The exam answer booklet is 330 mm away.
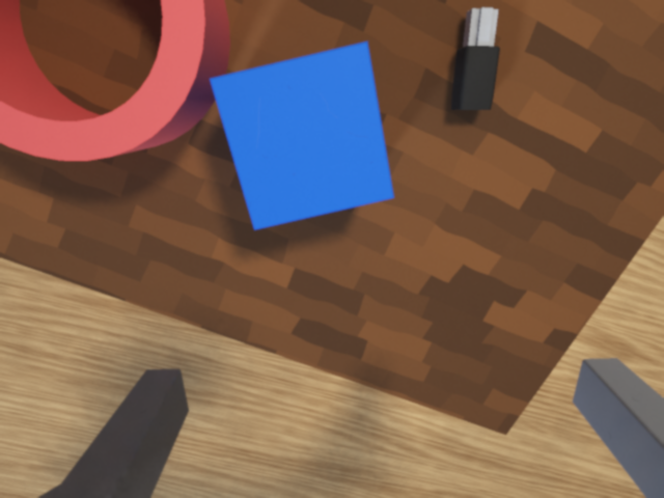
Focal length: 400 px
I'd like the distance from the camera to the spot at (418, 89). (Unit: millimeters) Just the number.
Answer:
194
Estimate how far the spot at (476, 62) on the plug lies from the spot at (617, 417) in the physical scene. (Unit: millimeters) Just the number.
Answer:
151
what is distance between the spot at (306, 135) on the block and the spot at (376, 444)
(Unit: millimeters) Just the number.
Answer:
211
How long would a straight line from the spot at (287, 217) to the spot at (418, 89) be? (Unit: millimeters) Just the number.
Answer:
96
